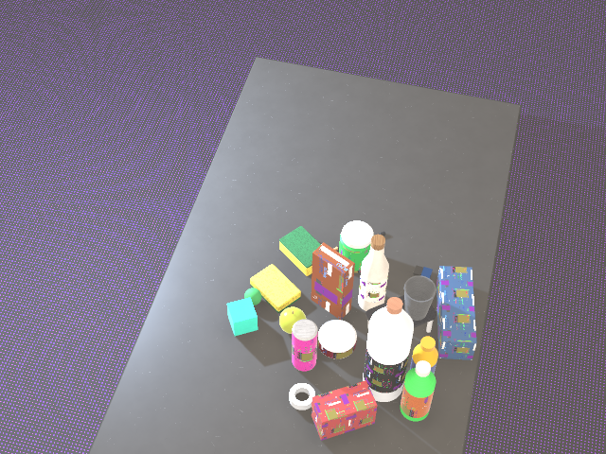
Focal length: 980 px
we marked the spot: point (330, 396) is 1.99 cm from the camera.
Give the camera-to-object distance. Roughly 1.99 m. The 1.99 cm figure must have the wrong number or unit.
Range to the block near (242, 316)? About 2.14 m
